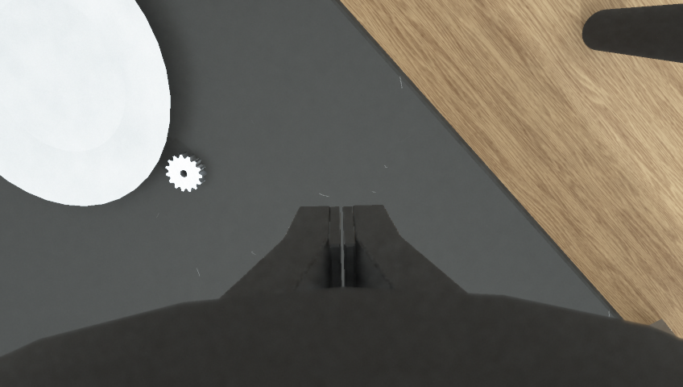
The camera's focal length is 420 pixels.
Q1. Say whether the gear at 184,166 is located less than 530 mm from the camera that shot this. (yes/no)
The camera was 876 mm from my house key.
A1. Yes.

